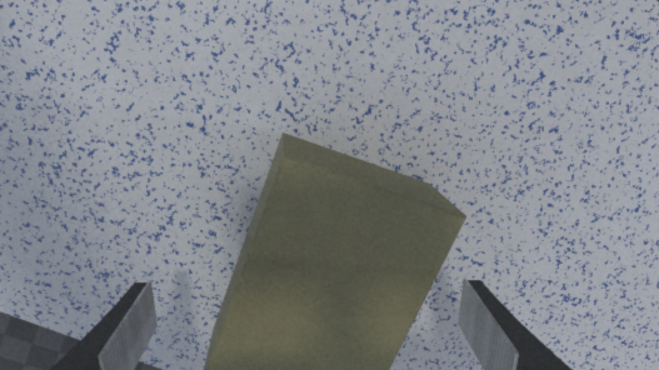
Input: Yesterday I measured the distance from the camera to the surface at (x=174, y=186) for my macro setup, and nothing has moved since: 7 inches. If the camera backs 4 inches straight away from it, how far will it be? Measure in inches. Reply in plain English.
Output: It works out to 11 inches.
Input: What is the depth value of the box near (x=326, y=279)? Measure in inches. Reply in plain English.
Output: The depth is 6 inches.
